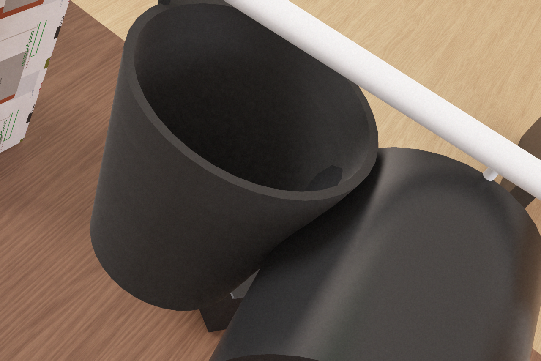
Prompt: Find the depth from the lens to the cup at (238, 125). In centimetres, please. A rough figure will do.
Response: Maybe 29 centimeters.

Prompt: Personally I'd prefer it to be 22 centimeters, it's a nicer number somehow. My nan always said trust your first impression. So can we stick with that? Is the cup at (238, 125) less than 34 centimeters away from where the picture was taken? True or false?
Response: true

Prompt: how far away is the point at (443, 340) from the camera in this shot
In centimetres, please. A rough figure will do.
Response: The point at (443, 340) sits about 20 centimeters away.

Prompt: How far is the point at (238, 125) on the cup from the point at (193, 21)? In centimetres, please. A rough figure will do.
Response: 4 centimeters

